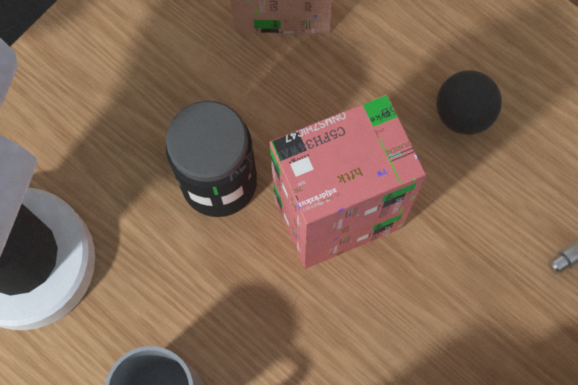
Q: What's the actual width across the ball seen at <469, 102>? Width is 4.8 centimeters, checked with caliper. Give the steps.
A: True size = 4.8 cm (as stated)
So the width is 4.8 cm.
